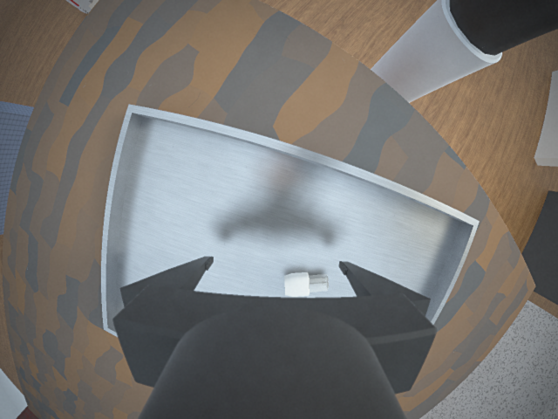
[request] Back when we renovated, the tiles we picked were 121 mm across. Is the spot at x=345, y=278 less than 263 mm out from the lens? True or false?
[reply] true
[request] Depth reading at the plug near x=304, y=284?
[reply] 172 mm
